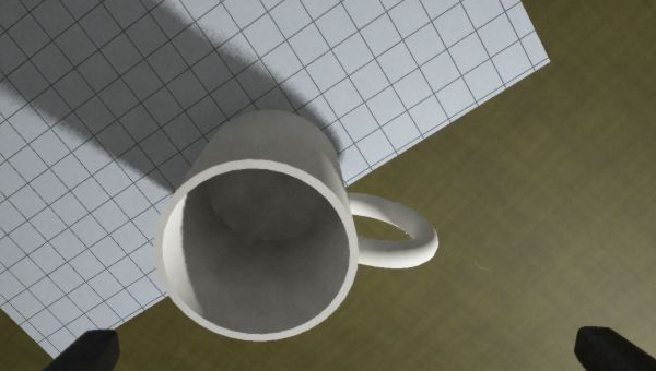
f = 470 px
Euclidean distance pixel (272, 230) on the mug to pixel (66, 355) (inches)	5.5
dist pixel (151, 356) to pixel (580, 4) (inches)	11.1
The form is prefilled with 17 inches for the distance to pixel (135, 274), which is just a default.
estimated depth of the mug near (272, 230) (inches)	9.3
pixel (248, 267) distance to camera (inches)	8.3
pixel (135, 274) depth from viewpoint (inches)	9.7
